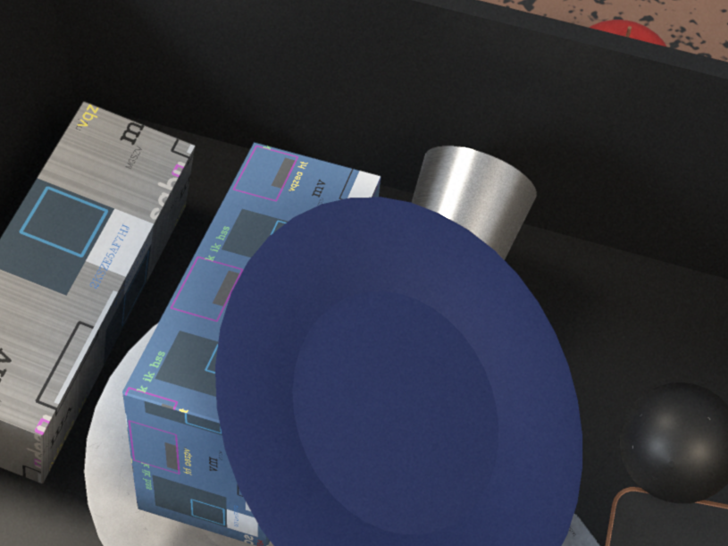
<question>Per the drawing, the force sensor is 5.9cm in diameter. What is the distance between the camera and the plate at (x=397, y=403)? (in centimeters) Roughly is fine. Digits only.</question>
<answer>59</answer>
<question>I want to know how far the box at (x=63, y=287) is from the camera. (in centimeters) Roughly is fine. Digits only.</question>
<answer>72</answer>
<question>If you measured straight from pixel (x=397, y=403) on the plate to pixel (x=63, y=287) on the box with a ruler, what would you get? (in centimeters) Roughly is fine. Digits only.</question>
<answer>23</answer>
